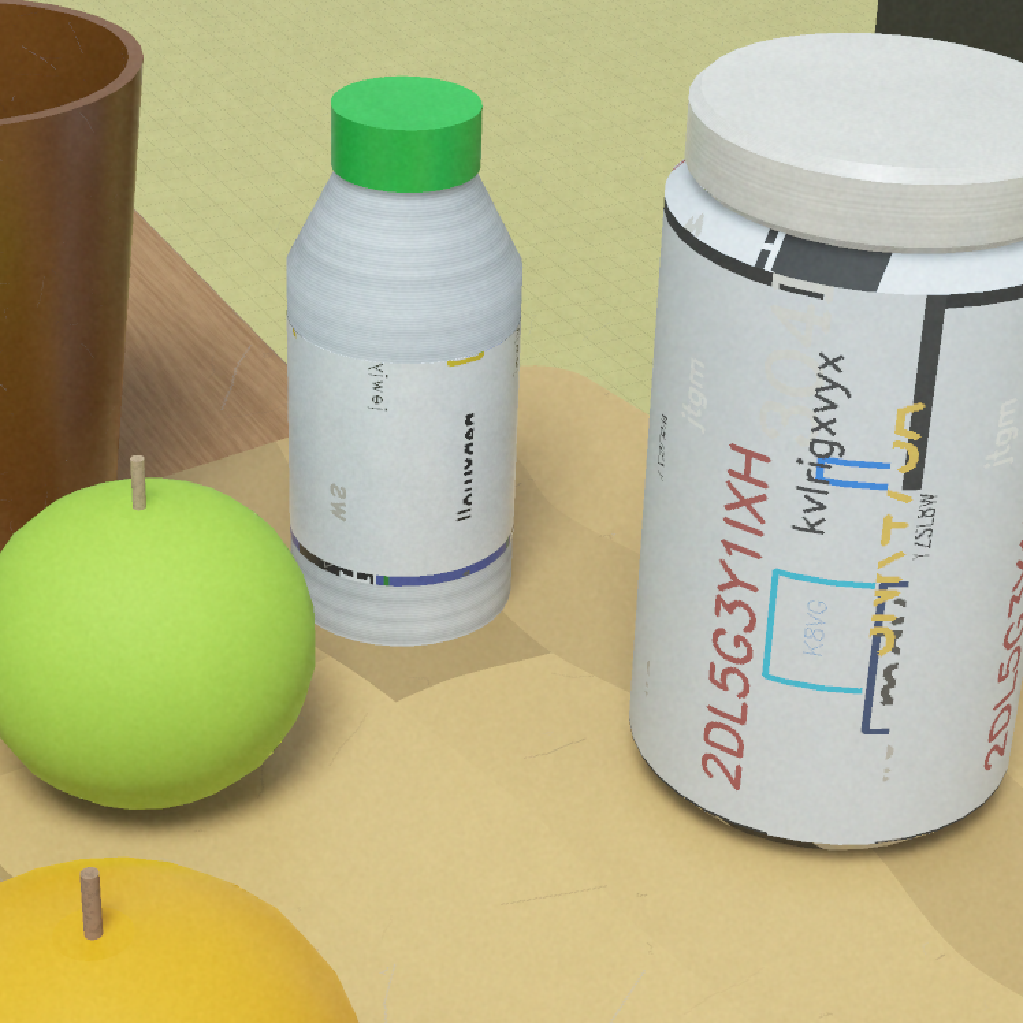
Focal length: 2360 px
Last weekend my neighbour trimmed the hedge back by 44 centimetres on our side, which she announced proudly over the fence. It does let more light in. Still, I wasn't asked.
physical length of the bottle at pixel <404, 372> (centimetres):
12
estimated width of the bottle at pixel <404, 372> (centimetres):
5
